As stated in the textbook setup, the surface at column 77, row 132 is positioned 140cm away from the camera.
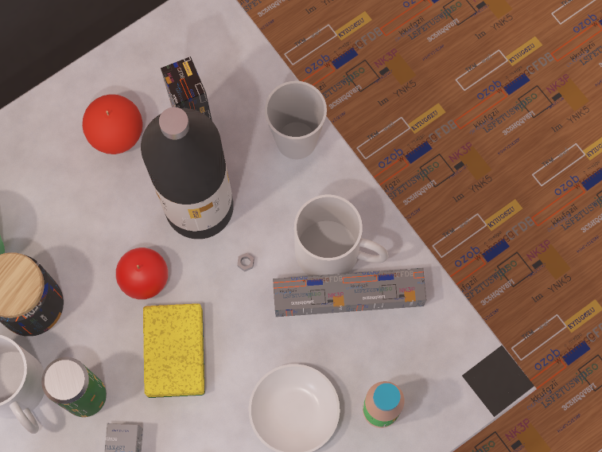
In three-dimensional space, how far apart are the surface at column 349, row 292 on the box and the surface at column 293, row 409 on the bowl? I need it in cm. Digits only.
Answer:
14
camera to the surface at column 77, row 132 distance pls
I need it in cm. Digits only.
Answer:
140
